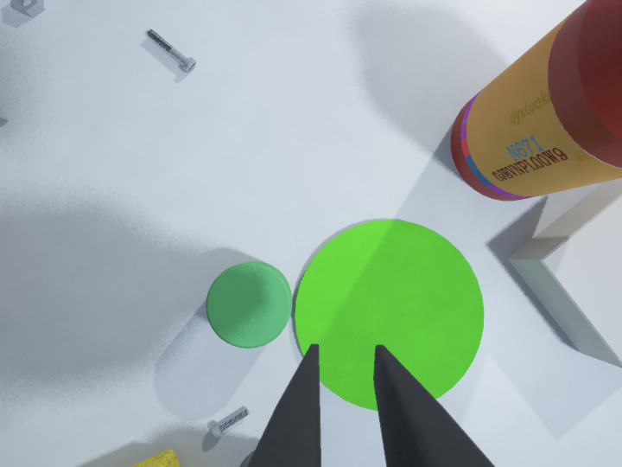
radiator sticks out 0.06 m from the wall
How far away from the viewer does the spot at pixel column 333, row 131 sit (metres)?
0.235
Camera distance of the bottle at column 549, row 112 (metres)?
0.149
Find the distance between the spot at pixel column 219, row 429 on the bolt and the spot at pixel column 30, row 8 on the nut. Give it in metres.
0.238
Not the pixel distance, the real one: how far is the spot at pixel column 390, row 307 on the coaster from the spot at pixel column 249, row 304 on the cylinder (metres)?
0.077
